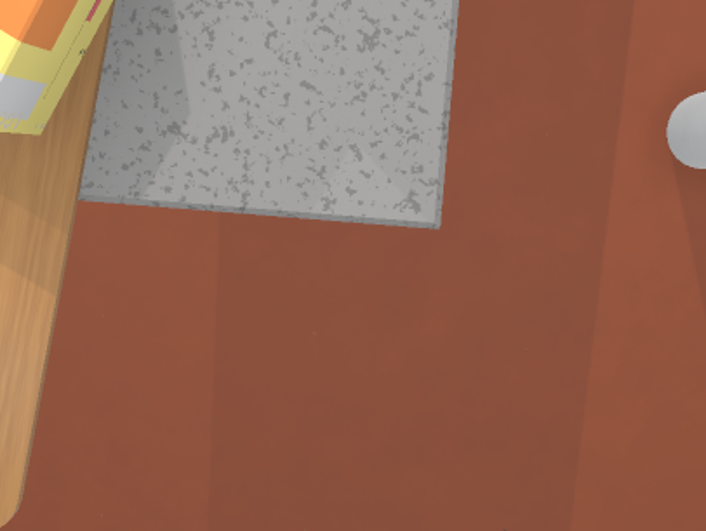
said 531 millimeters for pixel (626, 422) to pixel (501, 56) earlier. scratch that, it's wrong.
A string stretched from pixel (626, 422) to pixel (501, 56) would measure 485 millimeters.
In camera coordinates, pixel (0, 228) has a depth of 232 millimeters.
